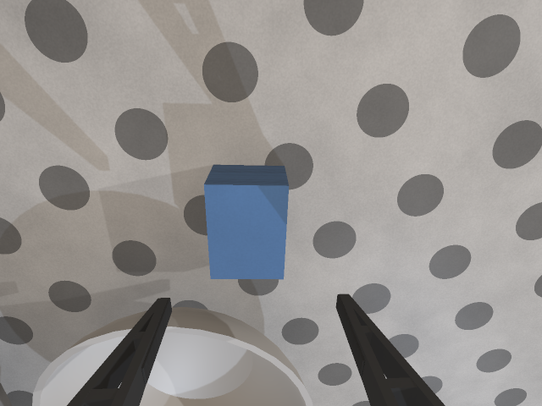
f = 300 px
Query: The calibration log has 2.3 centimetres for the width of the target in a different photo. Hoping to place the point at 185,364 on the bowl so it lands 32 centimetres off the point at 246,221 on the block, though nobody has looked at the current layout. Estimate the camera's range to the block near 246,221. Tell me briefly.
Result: I'd estimate 11 centimetres.
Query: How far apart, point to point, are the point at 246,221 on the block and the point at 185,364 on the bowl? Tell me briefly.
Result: 10.8 centimetres or so.
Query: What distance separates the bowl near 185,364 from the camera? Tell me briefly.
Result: It's roughly 16.8 centimetres from the lens.
